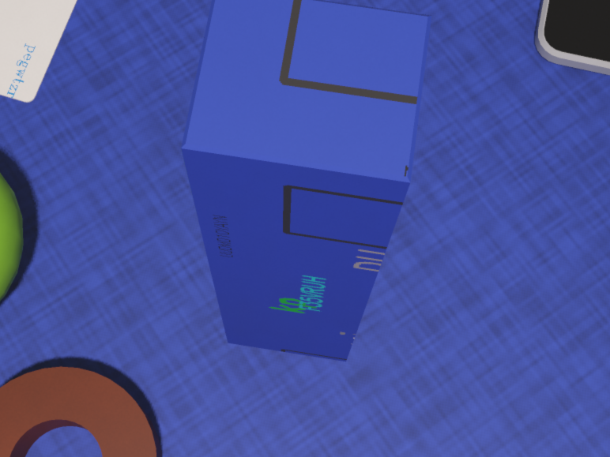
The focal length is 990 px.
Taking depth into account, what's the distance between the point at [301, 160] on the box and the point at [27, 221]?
21.7 cm

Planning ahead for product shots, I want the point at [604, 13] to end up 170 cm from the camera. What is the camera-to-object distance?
40.1 cm

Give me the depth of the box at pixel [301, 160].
18.6 cm

